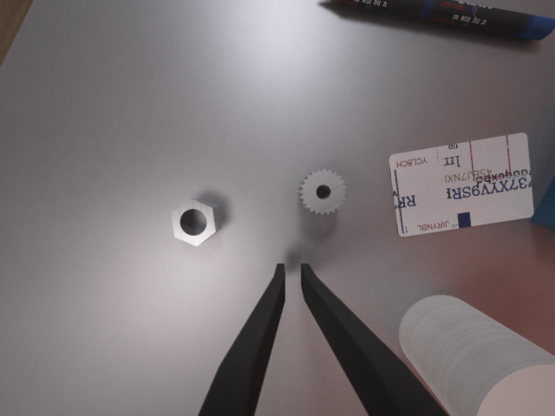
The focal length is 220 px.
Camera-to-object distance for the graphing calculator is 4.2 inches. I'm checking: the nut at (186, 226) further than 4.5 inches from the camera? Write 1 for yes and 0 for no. 1
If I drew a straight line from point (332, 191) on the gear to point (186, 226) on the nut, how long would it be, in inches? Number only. 3.7
